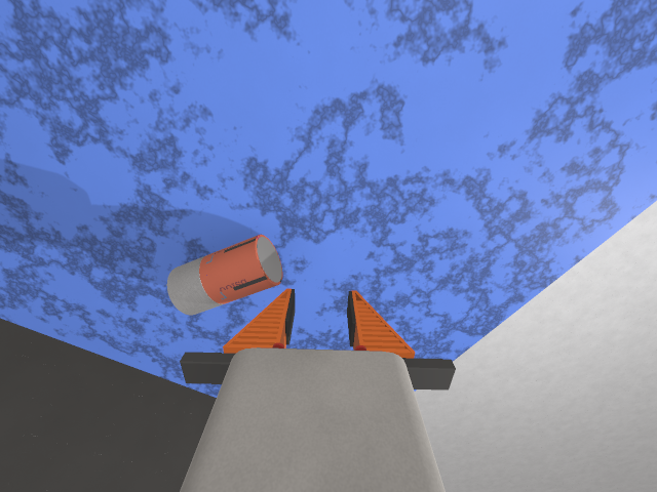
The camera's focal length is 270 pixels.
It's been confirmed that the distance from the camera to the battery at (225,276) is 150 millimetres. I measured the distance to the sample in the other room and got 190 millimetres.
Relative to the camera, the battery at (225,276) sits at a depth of 150 millimetres.
